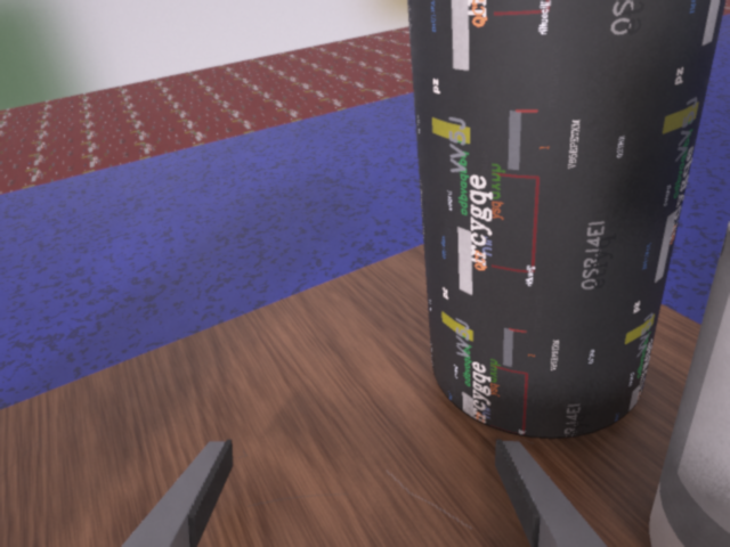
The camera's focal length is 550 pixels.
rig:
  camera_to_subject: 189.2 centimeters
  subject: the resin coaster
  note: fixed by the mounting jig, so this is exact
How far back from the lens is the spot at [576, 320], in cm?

13.1

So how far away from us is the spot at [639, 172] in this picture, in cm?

11.3

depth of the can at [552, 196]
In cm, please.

11.5

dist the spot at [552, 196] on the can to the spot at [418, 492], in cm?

8.6

